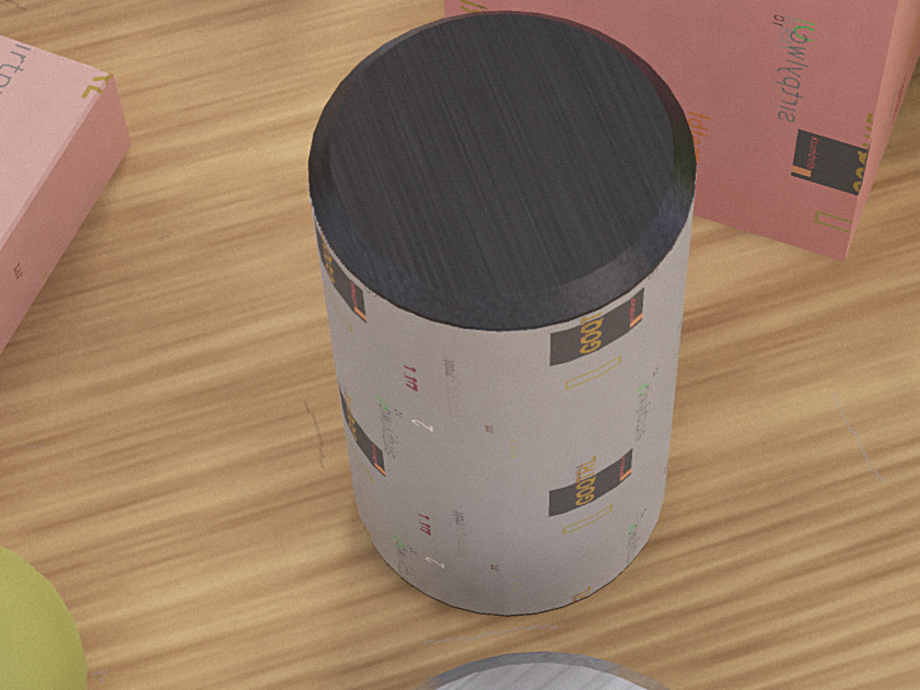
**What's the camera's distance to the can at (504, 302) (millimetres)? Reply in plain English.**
Roughly 372mm.

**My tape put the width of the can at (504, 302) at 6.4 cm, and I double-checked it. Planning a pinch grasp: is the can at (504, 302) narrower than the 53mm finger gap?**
No.

